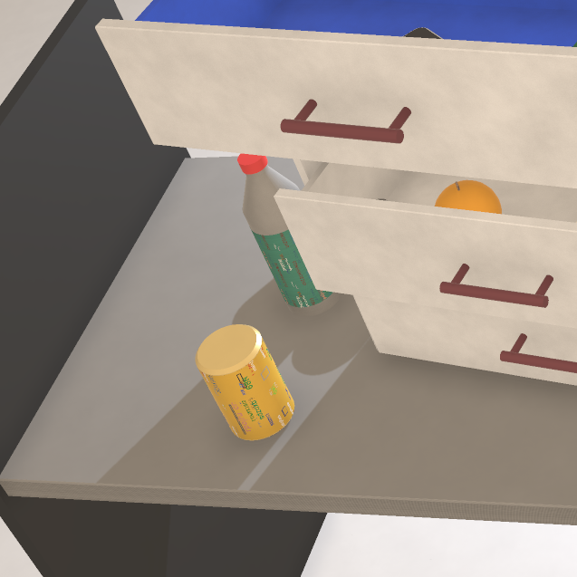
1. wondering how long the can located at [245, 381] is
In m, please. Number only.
0.13
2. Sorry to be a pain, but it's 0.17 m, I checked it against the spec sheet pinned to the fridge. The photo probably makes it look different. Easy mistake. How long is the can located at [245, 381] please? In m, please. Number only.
0.17
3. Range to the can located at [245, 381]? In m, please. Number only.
2.48
